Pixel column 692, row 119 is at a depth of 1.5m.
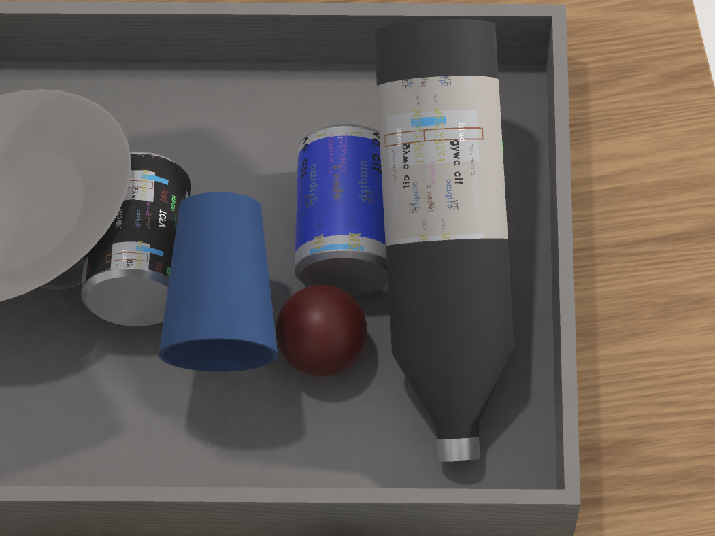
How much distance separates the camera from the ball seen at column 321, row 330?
That's 1.38m.
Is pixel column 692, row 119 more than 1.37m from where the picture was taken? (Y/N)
Y
